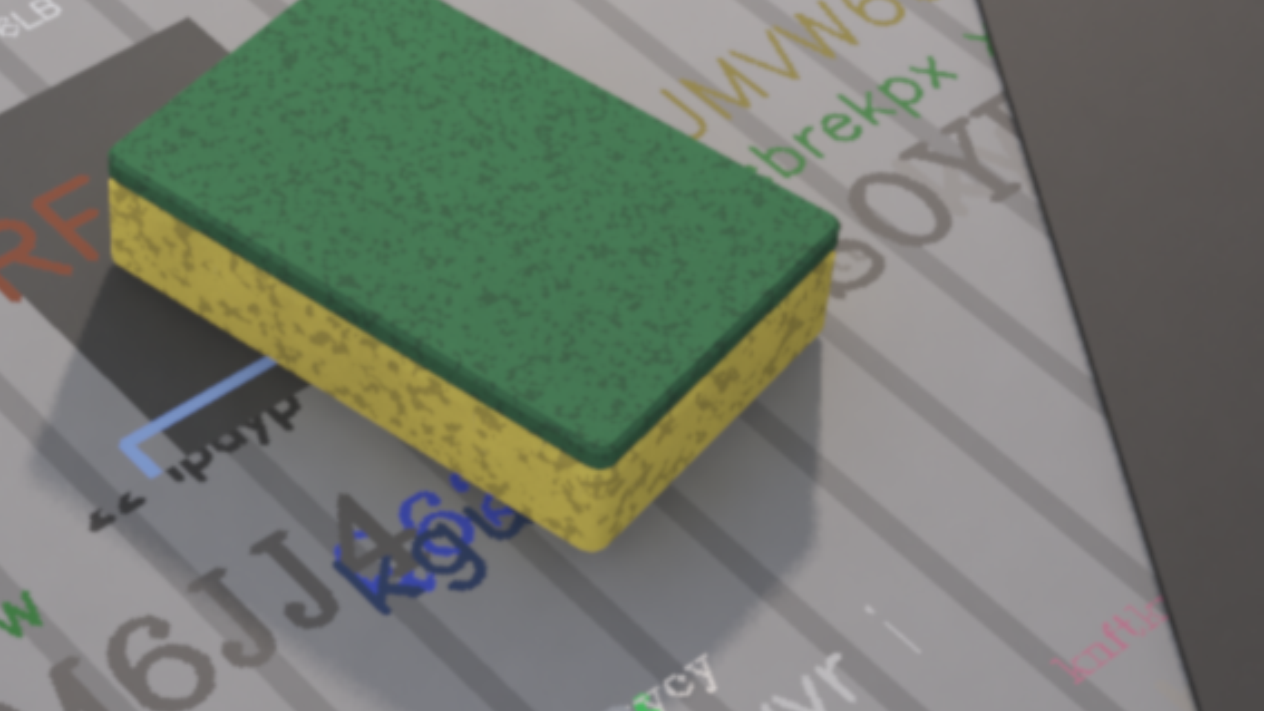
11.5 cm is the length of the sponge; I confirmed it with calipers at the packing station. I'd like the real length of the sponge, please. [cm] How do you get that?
True size ≈ 11.5 cm (your figure)
So the length is 11.5 cm.
